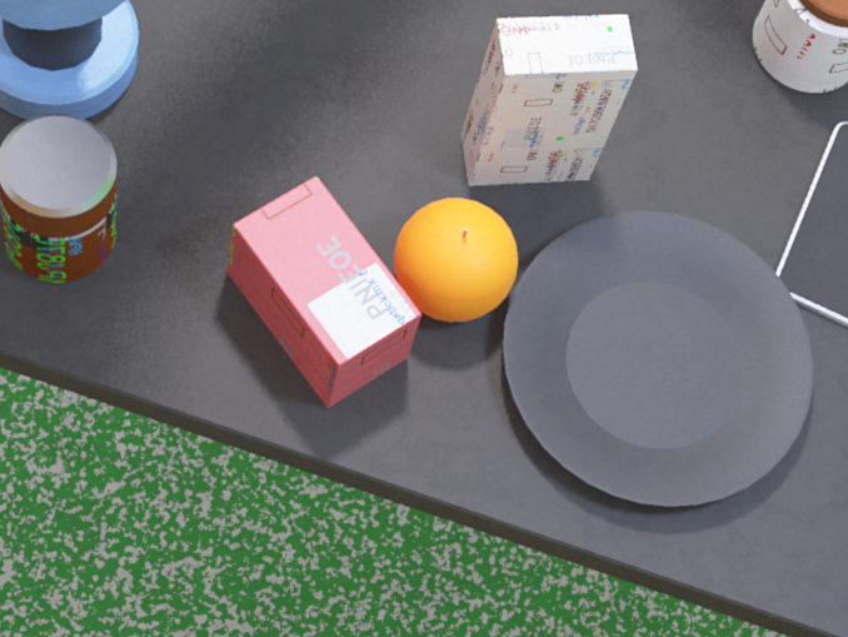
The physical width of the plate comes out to 0.22 metres.
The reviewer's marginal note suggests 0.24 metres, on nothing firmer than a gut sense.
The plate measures 0.22 metres across.
